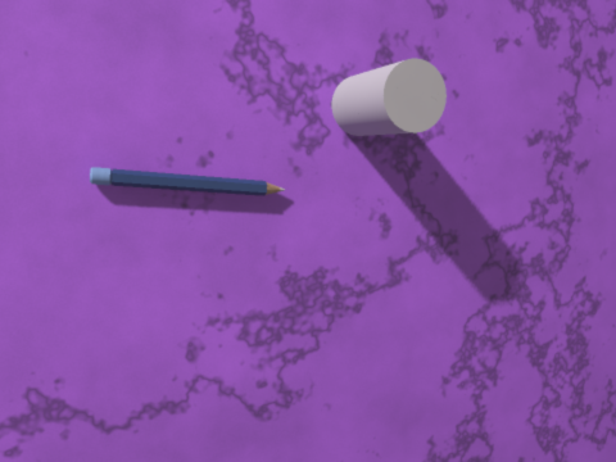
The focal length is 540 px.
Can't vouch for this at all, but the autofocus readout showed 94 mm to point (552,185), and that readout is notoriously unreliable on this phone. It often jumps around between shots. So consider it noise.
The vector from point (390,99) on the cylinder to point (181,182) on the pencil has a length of 113 mm.
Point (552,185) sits 376 mm from the camera.
